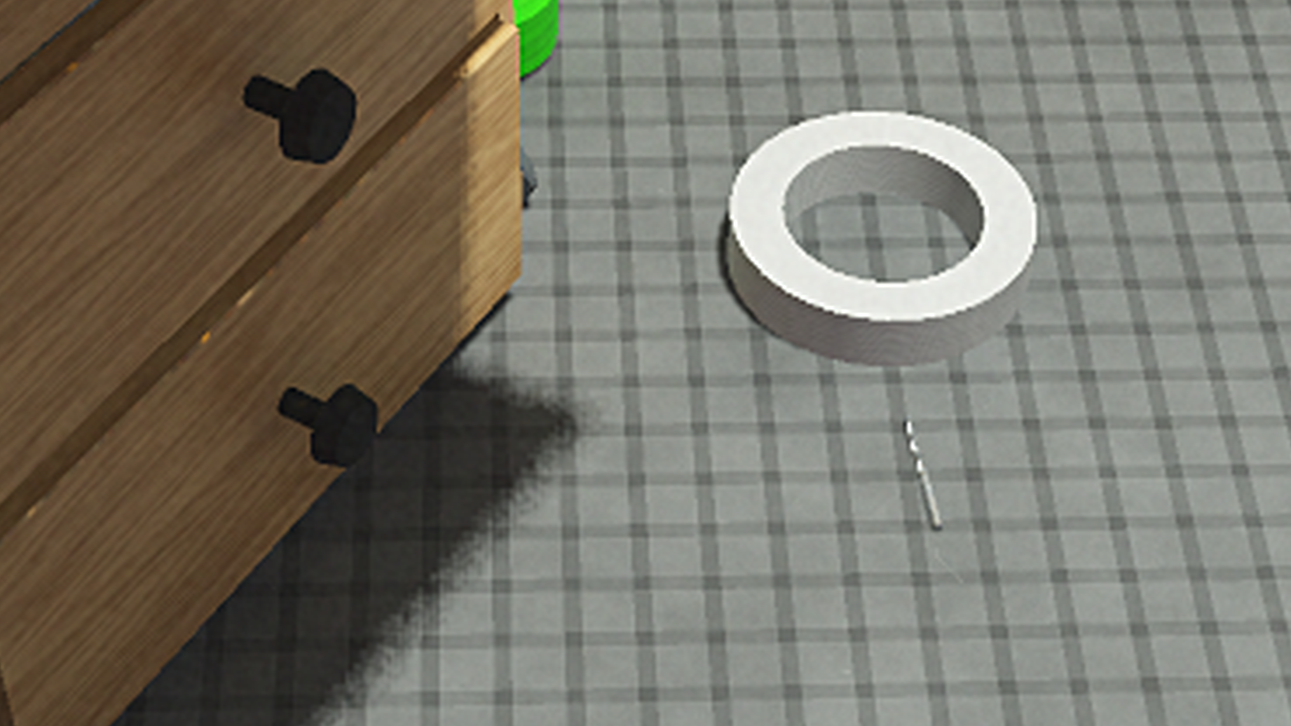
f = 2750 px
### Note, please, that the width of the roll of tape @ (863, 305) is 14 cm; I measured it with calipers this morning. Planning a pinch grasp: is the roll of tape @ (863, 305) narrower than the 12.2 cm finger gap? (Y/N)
N

